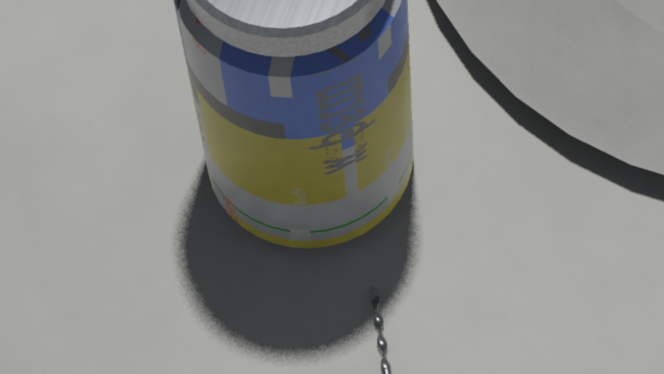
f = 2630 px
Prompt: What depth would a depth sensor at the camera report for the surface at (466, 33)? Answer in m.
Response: 0.869

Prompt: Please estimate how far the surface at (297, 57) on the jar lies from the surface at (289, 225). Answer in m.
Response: 0.106

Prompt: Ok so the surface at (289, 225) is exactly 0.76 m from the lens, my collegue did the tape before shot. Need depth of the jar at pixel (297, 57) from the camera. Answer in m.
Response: 0.674

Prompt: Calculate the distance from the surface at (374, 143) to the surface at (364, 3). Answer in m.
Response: 0.072

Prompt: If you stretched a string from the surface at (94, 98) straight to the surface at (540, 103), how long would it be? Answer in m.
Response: 0.136

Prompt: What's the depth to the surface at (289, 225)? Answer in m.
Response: 0.76

